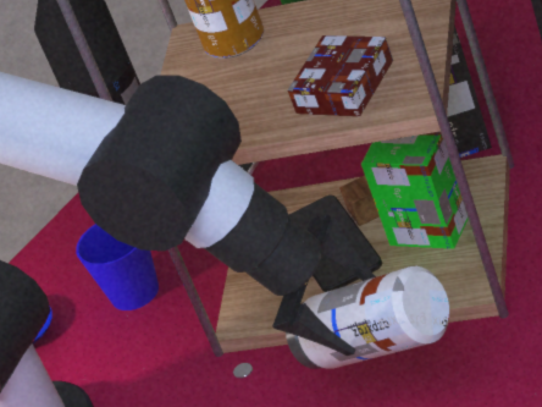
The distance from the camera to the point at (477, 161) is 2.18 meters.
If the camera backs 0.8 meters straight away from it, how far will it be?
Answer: 2.98 meters
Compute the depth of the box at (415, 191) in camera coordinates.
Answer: 2.04 meters
